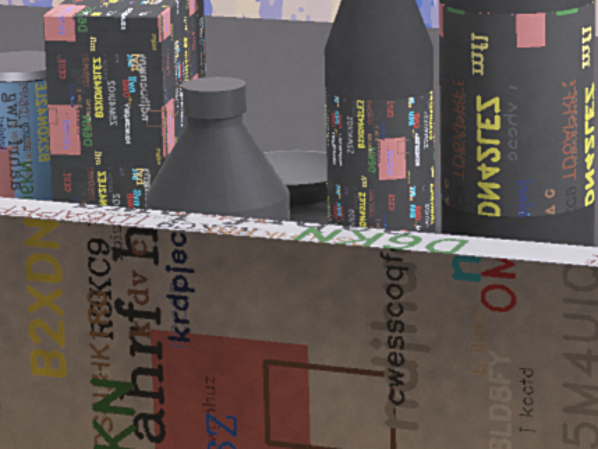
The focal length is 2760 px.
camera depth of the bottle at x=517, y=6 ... 1.51 metres
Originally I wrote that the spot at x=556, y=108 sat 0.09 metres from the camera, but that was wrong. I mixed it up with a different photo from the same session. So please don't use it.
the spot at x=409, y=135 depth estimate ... 1.51 metres
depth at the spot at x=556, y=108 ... 1.53 metres
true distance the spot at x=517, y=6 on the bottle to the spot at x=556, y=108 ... 0.06 metres
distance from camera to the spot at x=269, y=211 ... 1.28 metres
